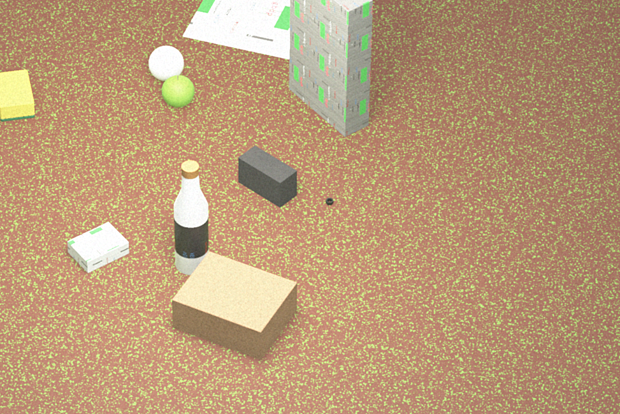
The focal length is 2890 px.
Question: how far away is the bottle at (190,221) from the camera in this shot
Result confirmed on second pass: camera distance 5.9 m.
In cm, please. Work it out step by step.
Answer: Distance = 590.0 cm (from the question)
Answer: 590.0 cm
